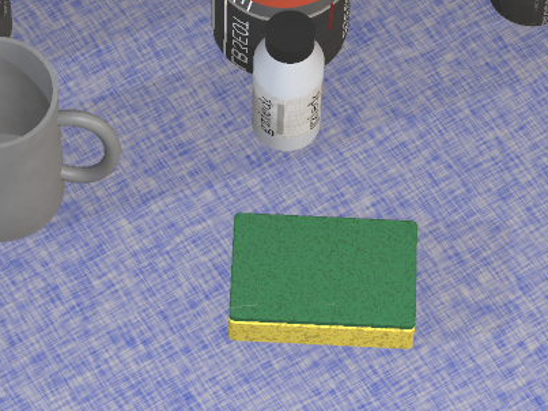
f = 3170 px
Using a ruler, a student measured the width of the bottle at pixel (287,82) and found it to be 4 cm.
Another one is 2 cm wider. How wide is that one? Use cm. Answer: 6 cm
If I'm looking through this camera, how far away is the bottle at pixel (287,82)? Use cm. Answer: 181 cm
